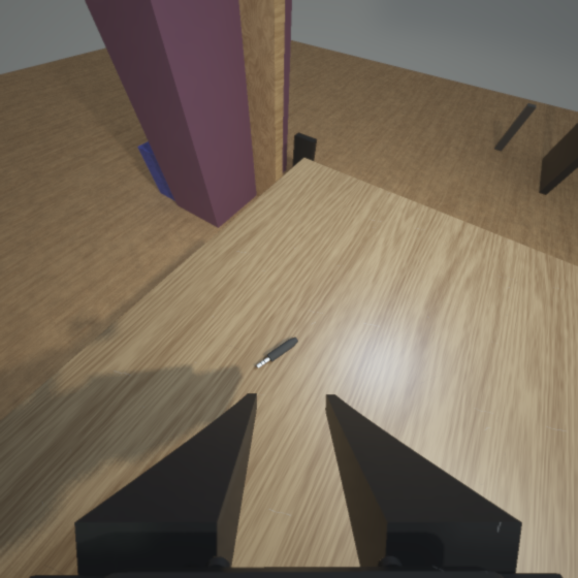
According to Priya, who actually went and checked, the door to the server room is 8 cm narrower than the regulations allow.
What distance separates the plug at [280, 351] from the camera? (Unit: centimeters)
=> 22.3 centimeters.
